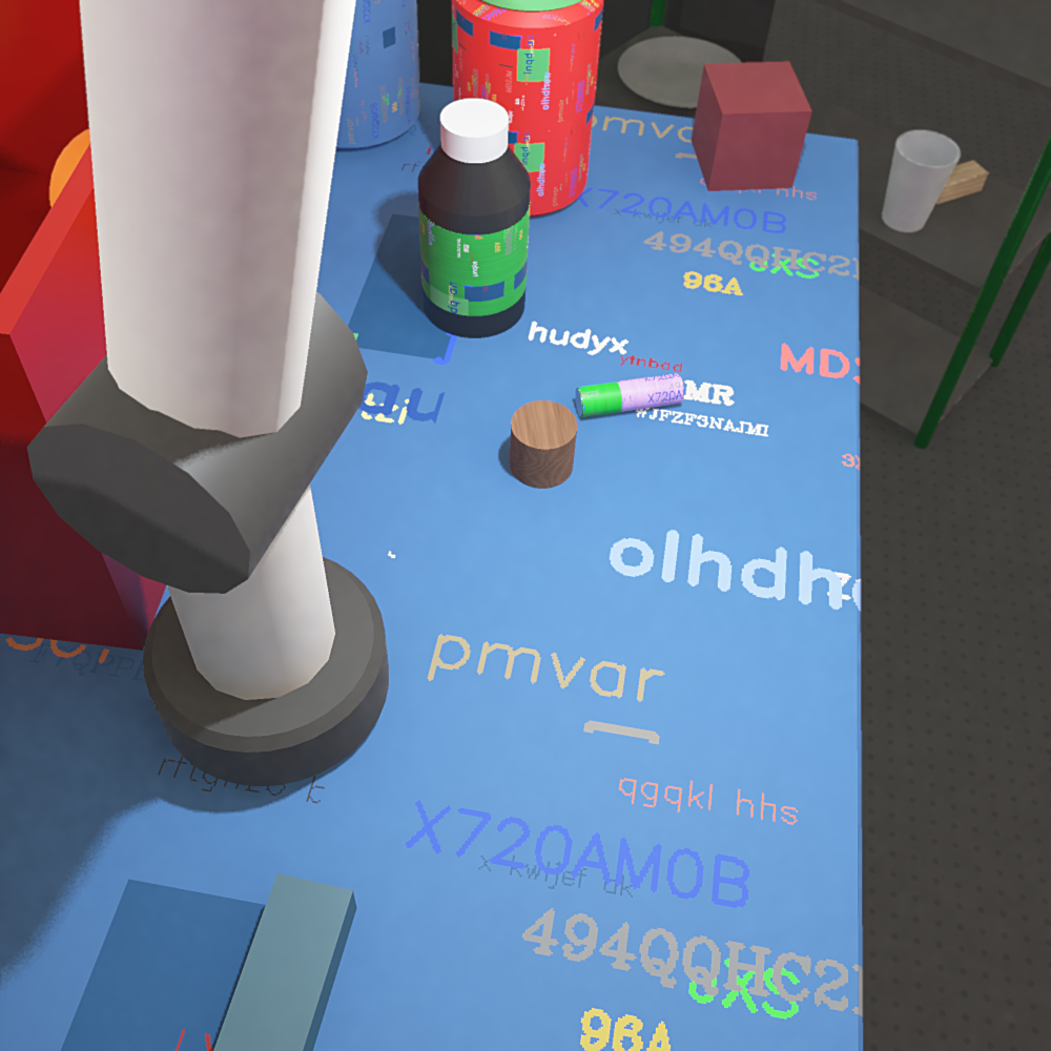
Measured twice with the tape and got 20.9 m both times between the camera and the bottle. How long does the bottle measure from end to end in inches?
Somewhere around 4.5 in.
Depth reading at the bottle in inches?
That 20.9 m doesn't fit this picture. I'd estimate 20.9 in.
